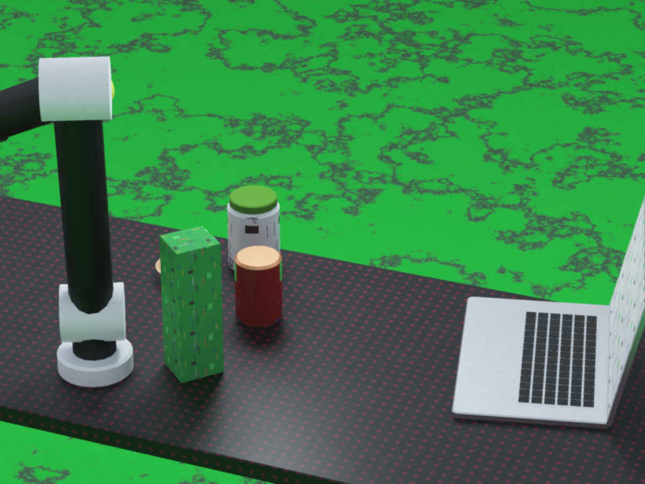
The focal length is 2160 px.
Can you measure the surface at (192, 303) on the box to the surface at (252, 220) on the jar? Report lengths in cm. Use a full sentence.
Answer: The direct distance between the surface at (192, 303) on the box and the surface at (252, 220) on the jar works out to 32 centimeters.
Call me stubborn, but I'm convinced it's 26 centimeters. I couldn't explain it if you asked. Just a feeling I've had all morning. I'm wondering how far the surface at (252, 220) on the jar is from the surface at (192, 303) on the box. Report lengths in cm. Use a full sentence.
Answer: The distance from the surface at (192, 303) on the box to the surface at (252, 220) on the jar is 32 centimeters.
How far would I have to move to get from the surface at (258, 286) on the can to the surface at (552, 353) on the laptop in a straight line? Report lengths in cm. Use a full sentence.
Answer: The distance from the surface at (258, 286) on the can to the surface at (552, 353) on the laptop is 46 centimeters.
